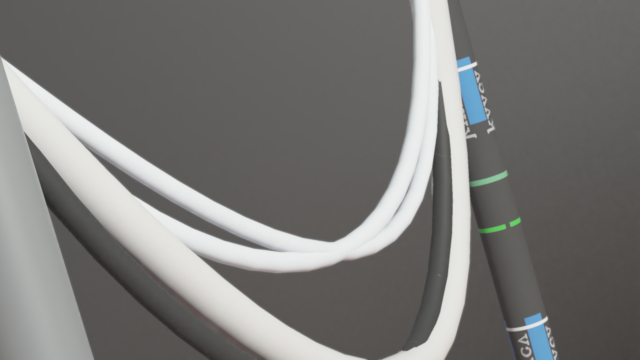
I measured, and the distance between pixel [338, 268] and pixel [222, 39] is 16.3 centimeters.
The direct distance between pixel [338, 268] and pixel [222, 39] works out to 16.3 centimeters.
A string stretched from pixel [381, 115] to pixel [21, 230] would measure 77.4 centimeters.
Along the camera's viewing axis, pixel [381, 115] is 126.8 centimeters out.
